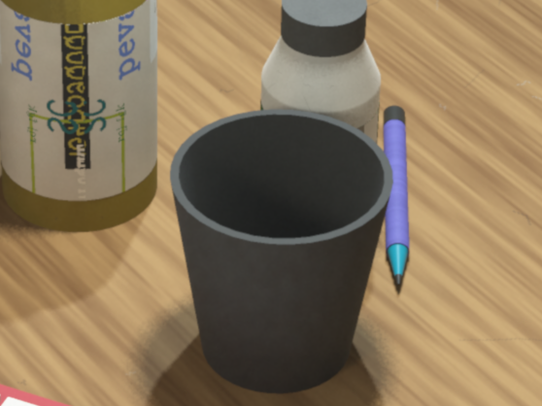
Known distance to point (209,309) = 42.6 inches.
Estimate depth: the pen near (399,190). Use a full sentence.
The camera depth at the pen near (399,190) is 47.2 inches.

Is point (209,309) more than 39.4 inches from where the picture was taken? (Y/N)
Y

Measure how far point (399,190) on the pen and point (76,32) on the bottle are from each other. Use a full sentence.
As the crow flies, point (399,190) on the pen to point (76,32) on the bottle is 7.1 inches.

